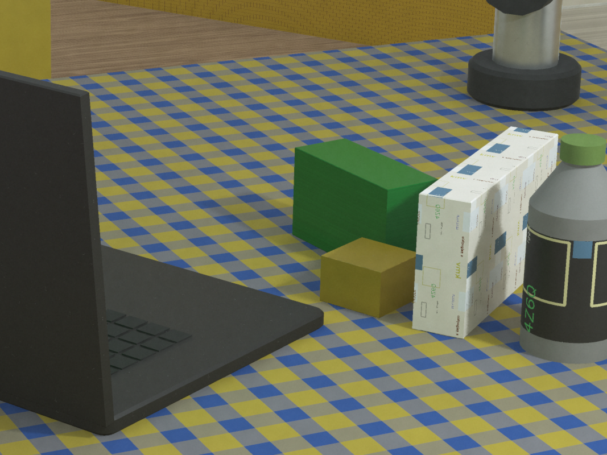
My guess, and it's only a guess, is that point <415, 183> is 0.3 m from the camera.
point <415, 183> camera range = 1.6 m.
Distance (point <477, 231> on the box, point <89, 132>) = 0.3 m.
